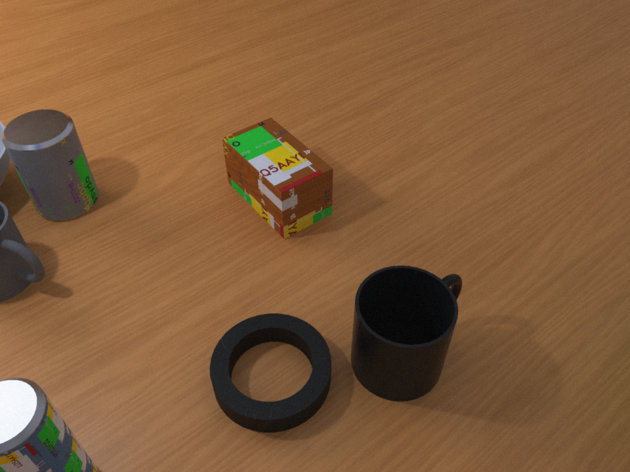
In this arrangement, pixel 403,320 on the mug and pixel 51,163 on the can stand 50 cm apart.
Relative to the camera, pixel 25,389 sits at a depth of 46 cm.
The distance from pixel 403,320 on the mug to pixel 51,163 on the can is 50 cm.
